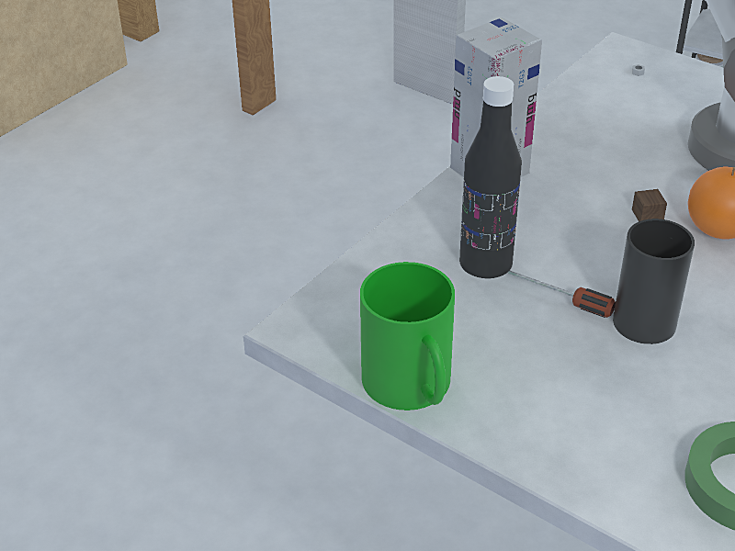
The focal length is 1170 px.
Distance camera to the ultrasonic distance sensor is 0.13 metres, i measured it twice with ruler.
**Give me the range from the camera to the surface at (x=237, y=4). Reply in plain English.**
The depth is 3.062 metres.

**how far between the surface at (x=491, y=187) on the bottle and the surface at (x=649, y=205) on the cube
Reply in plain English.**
Around 0.238 metres, point to point.

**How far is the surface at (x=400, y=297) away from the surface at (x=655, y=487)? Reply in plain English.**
Roughly 0.304 metres in a straight line.

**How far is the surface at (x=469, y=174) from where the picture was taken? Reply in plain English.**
Depth: 1.23 metres.

